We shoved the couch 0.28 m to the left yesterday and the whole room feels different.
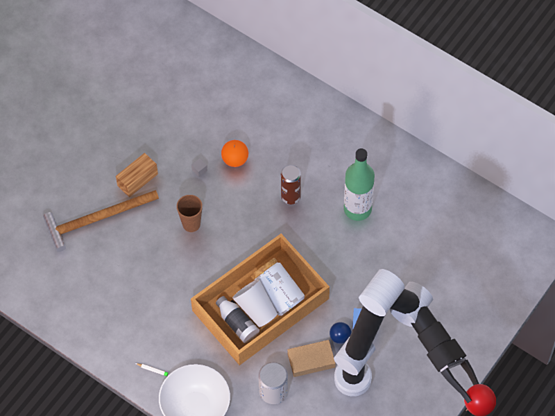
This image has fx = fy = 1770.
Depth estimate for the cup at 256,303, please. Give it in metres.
4.51
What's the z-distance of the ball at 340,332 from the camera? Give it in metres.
4.55
